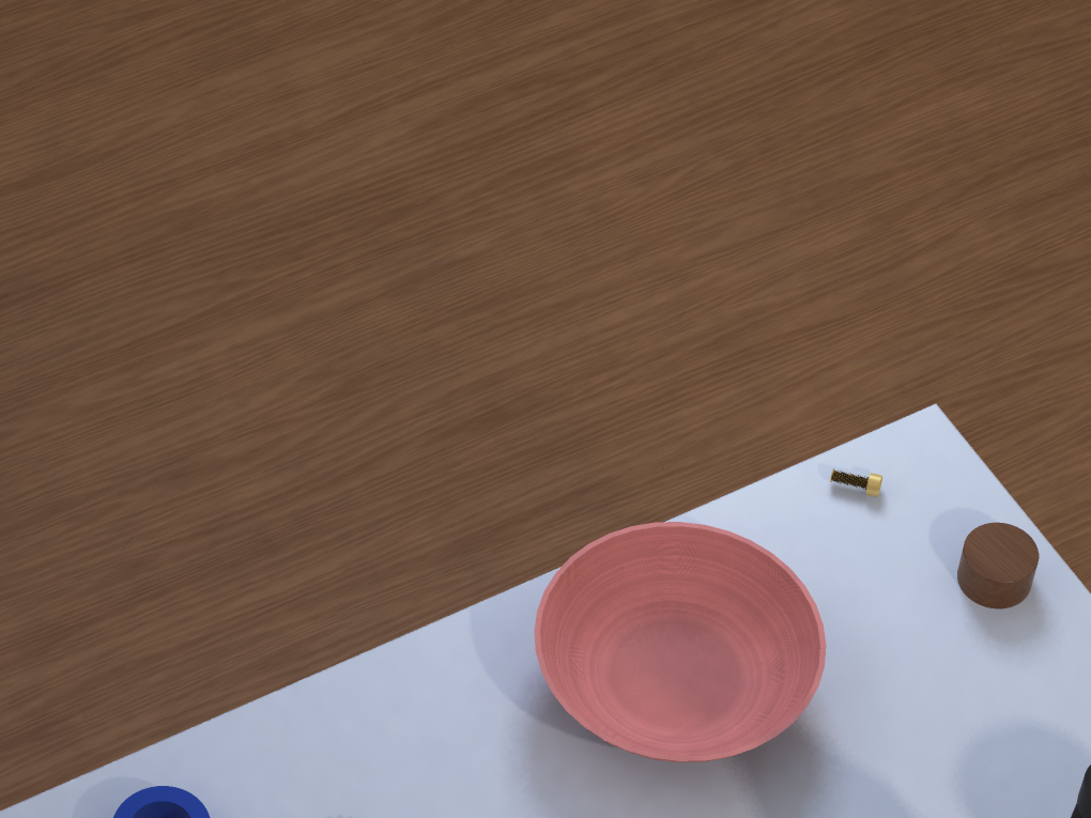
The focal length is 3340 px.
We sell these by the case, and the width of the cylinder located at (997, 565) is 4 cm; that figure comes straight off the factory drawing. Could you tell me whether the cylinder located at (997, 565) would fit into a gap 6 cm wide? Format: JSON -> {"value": true}
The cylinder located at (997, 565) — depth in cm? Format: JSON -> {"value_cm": 181}
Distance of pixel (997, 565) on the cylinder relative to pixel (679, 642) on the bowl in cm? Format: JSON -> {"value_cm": 18}
